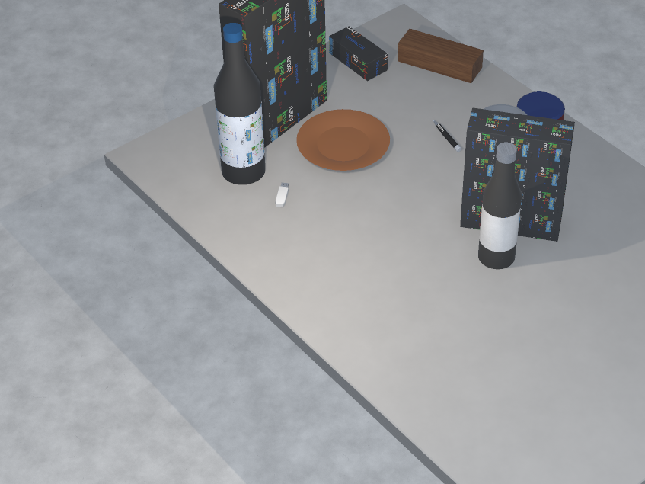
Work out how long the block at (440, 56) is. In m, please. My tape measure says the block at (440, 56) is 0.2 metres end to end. 0.2
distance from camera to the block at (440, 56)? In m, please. 3.21
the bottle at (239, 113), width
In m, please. 0.09
